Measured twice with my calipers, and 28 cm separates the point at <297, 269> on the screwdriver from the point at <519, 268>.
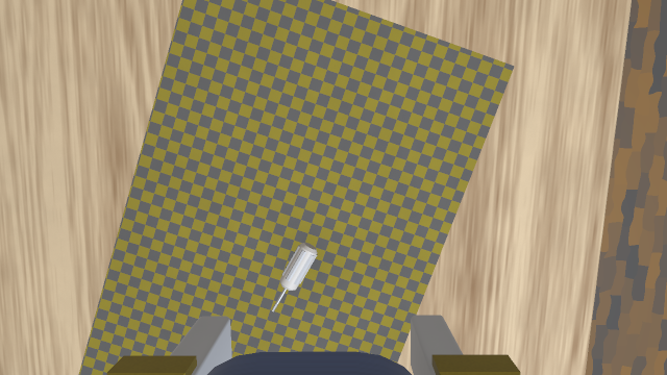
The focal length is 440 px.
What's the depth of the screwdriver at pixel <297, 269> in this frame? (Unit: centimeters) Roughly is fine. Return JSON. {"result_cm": 53}
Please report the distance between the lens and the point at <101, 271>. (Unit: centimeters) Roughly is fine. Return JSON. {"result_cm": 56}
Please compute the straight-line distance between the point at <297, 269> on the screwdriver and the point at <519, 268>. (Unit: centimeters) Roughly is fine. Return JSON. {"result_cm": 28}
